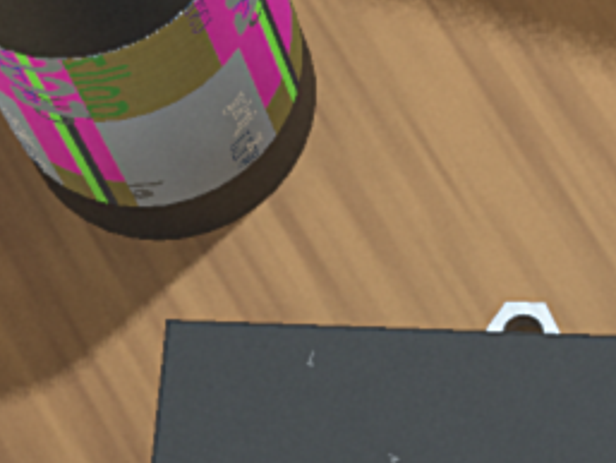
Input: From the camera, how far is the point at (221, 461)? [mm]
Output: 528 mm
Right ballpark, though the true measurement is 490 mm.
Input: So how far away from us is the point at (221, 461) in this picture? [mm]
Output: 490 mm
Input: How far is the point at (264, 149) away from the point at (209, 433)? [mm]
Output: 61 mm
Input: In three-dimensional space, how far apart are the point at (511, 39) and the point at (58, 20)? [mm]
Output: 94 mm
